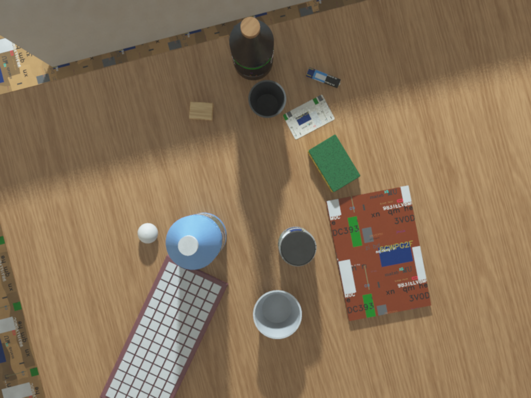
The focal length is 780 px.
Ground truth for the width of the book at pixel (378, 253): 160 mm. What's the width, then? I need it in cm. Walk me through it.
Real span ≈ 16.0 cm (as stated)
Answer: 16.0 cm
